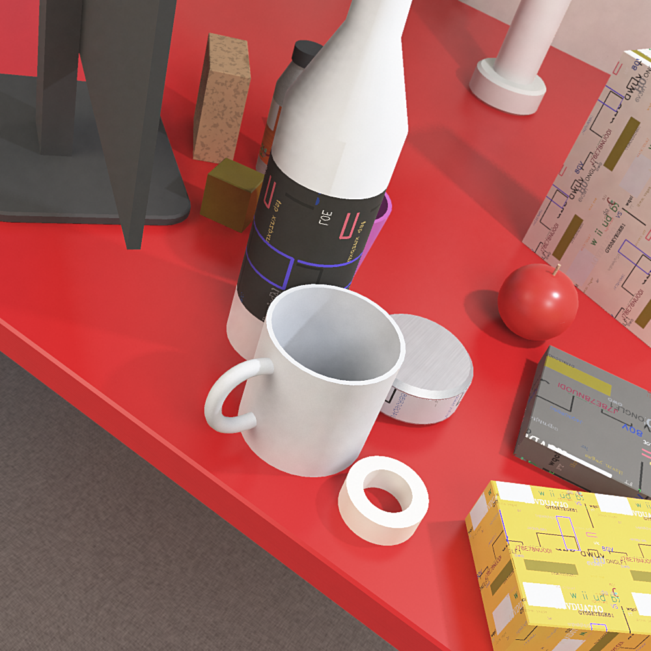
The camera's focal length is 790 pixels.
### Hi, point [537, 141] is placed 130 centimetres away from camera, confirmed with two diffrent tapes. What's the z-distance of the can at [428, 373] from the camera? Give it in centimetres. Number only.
73.1

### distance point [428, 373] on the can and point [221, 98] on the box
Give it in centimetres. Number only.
42.7

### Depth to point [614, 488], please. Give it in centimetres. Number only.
72.5

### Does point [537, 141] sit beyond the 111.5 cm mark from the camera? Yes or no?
Yes.

